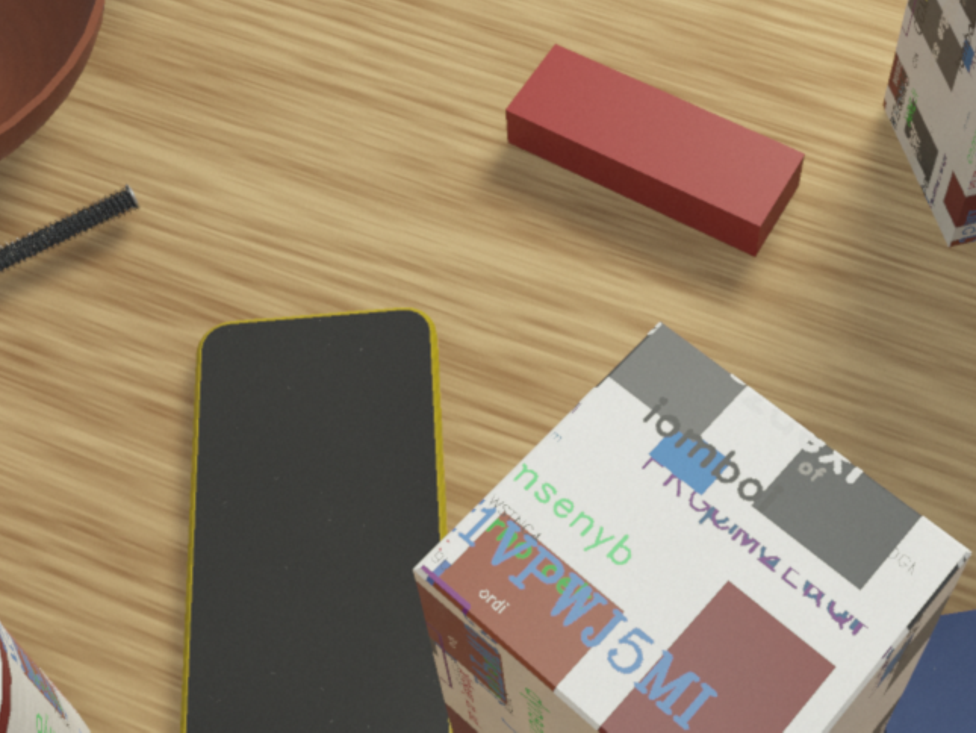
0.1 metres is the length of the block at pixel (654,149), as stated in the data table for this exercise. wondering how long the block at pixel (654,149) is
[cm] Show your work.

Real span ≈ 10.0 cm (given)
There's nothing to calculate: the length is 10.0 cm.
